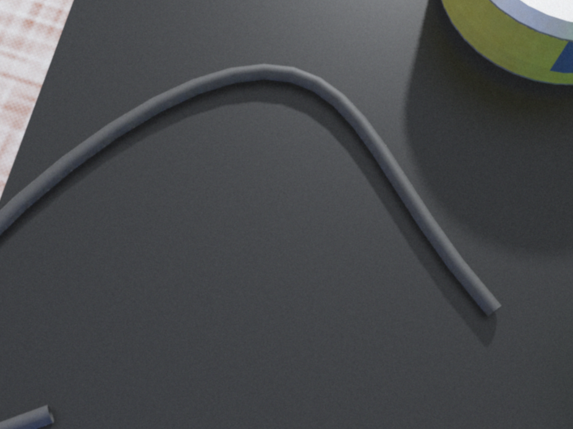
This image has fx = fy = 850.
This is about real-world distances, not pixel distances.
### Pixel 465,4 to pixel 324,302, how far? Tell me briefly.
Somewhere around 114mm.

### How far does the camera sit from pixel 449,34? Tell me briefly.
309mm, roughly.

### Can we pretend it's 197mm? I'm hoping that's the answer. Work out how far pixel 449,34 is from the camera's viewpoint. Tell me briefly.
309mm.

